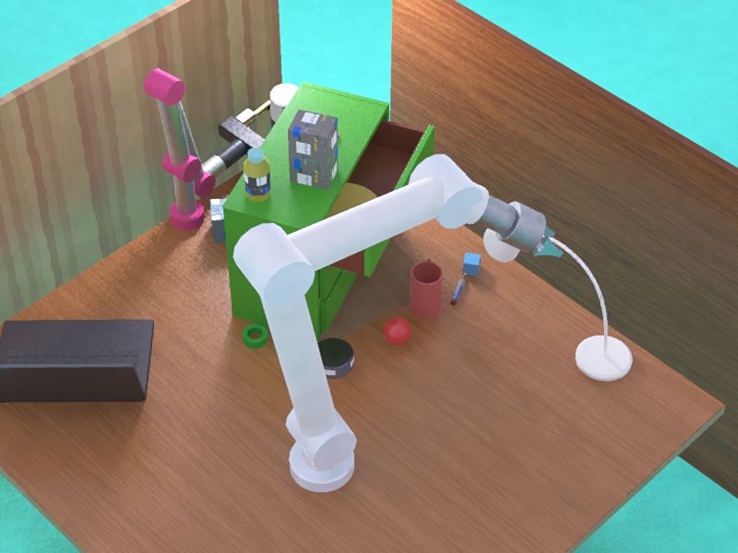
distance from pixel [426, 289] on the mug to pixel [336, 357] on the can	0.23 meters.
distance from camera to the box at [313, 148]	2.96 meters.
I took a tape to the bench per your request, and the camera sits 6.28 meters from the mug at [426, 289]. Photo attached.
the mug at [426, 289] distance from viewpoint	6.28 meters.
